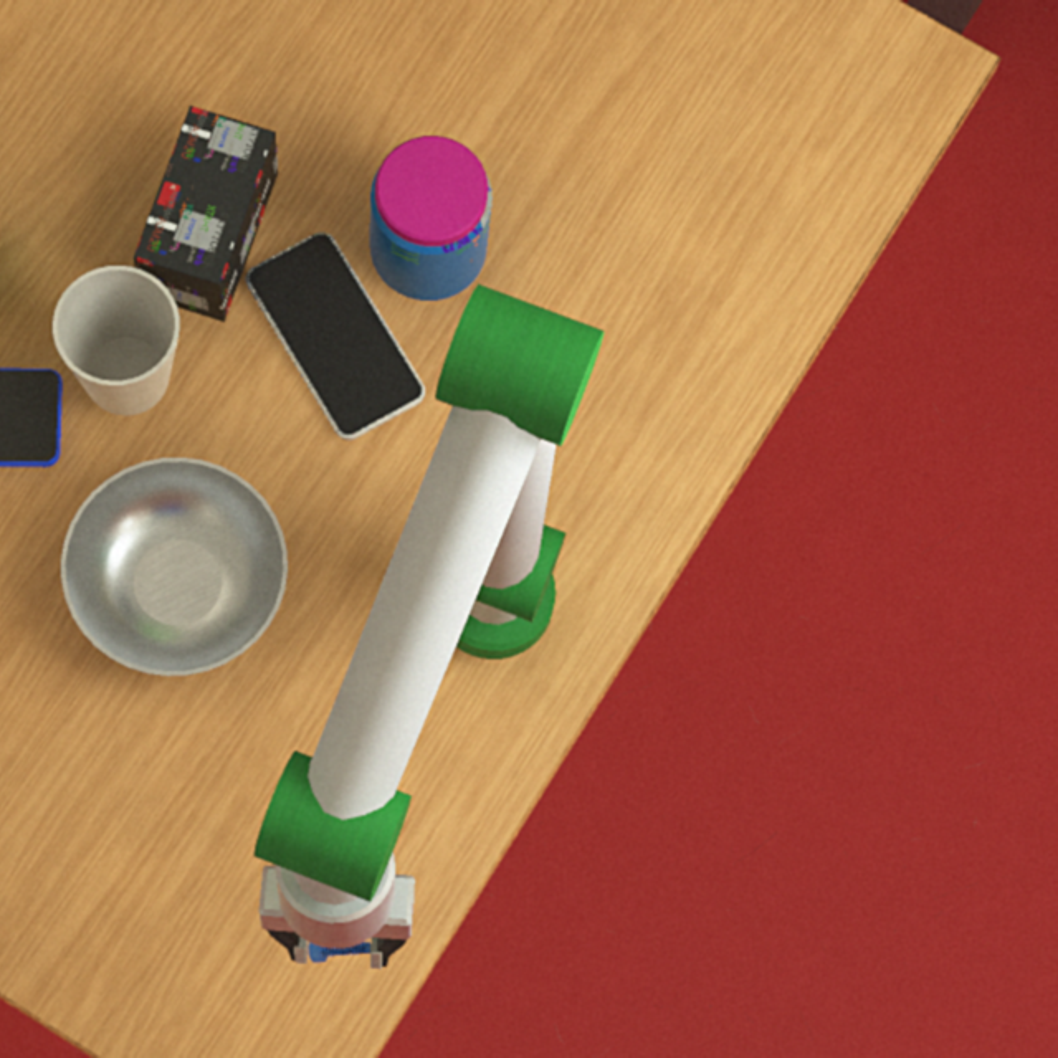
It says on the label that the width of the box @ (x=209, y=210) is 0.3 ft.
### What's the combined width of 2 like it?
0.6 ft

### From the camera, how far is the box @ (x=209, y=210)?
~8.6 ft

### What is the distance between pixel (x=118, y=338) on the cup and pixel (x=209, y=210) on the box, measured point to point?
~0.5 ft

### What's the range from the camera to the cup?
~8.8 ft

